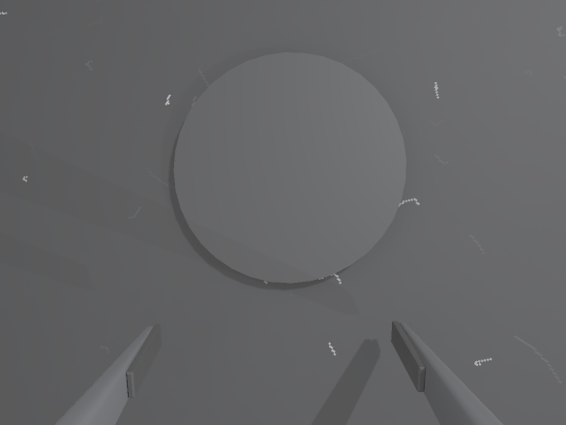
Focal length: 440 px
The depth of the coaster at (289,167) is 174 millimetres.
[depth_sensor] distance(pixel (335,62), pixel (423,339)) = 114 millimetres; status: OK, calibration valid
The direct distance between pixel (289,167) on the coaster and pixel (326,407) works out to 94 millimetres.
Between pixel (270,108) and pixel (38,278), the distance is 120 millimetres.
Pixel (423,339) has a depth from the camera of 167 millimetres.
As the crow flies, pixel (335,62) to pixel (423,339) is 114 millimetres.
